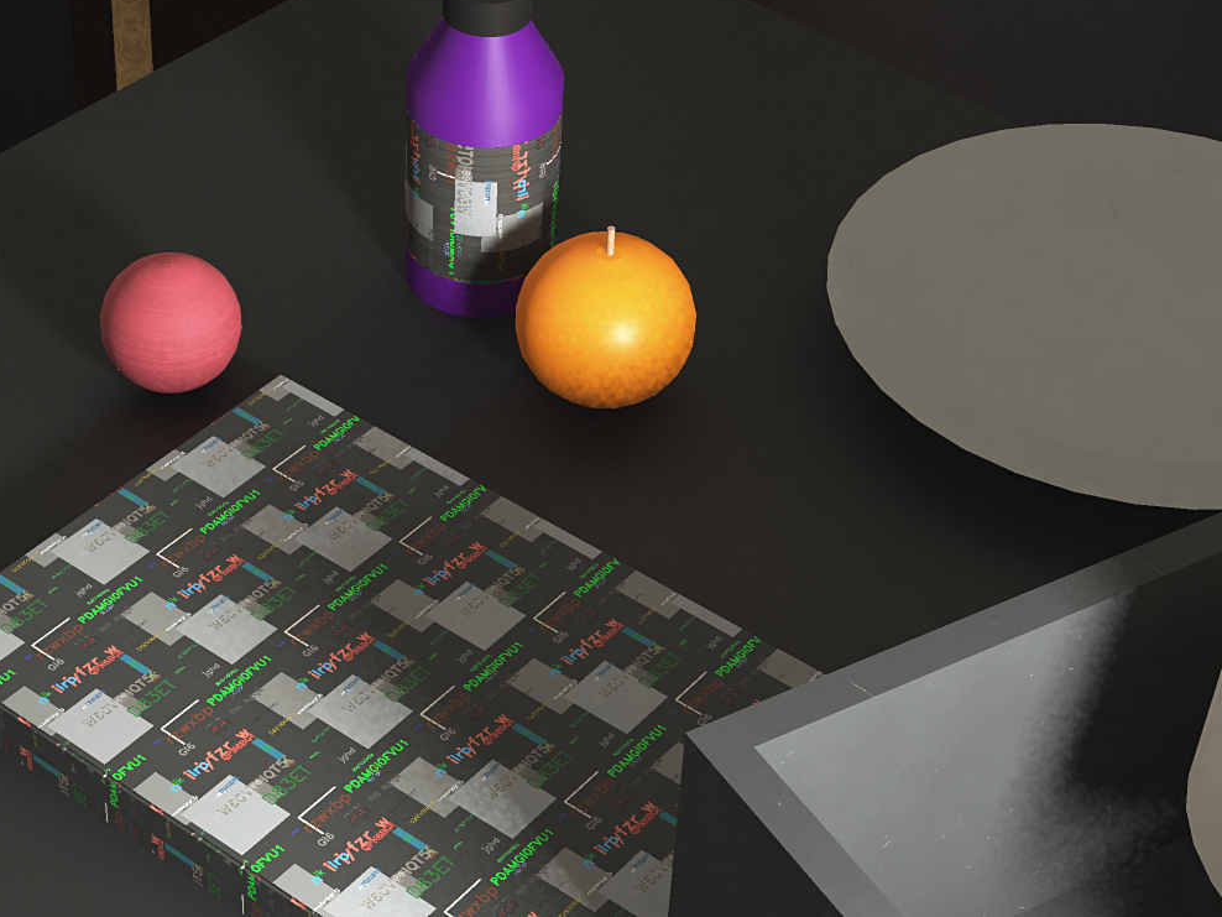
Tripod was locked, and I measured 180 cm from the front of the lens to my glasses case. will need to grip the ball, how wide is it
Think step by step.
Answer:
Distance from the camera: about 98.5 cm
Opposite edges: (100, 322), (240, 322)
Span in the image = 240 - 100 = 140 px
Focal length: about 2950 px
True span = distance from the camera * span in the image / focal length = 98.5 * 140 / 2950 = 4.7 cm
